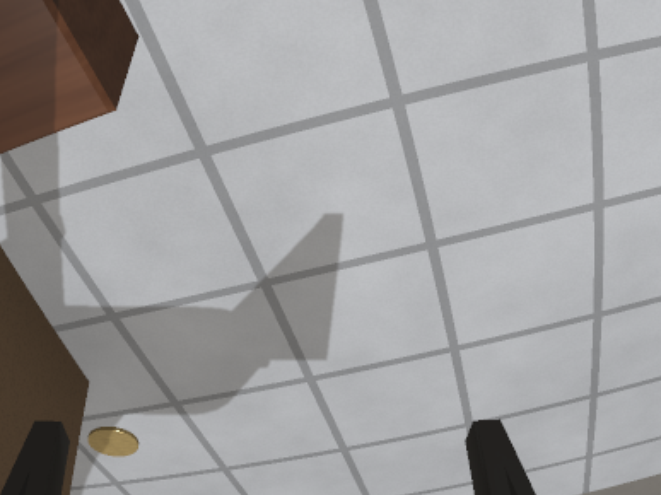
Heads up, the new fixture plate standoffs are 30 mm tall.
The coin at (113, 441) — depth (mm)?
291 mm
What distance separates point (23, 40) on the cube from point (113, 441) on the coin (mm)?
203 mm
